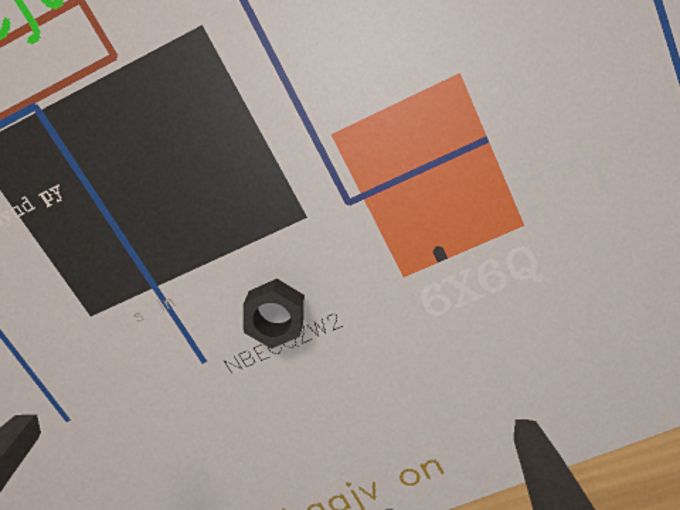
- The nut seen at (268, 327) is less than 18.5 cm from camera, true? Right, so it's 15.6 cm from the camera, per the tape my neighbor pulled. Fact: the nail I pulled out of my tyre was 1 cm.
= yes
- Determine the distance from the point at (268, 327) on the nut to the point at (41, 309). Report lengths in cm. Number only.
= 5.3
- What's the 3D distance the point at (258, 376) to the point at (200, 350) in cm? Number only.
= 1.5
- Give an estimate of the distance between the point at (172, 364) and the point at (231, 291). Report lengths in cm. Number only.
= 2.5
